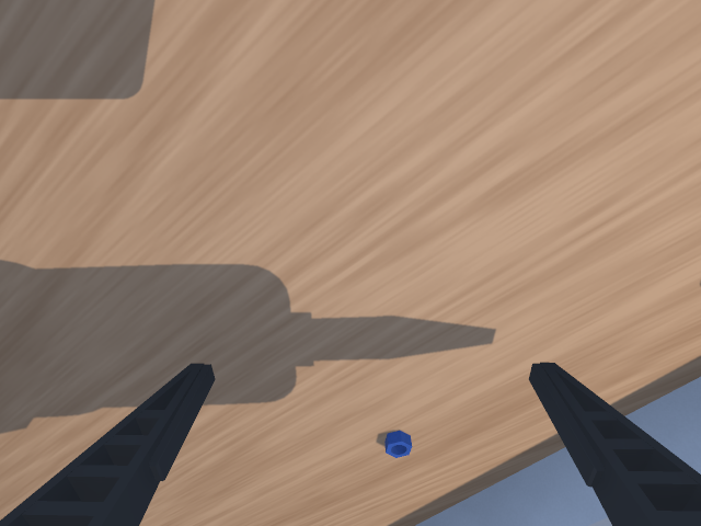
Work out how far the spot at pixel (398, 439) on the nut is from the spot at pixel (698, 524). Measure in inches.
Around 3.6 in
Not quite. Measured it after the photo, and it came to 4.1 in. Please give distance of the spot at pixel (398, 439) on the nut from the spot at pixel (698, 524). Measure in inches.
4.1 in
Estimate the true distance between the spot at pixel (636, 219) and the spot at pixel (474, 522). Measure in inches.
Around 6.4 in
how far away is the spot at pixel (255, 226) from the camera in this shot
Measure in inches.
Around 4.5 in
